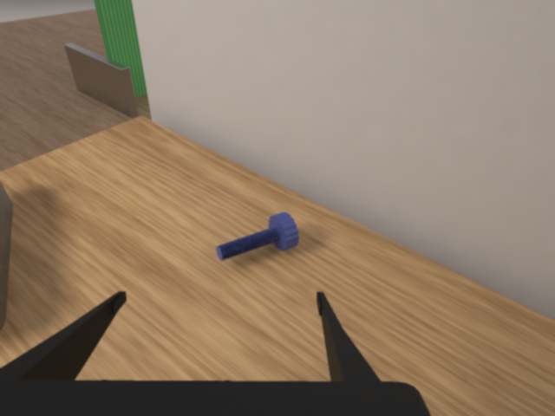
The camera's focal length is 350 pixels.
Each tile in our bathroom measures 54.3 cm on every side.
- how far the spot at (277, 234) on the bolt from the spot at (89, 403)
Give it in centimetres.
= 27.4
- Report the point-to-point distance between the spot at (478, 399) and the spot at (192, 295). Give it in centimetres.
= 24.6
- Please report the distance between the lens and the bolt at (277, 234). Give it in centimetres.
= 35.3
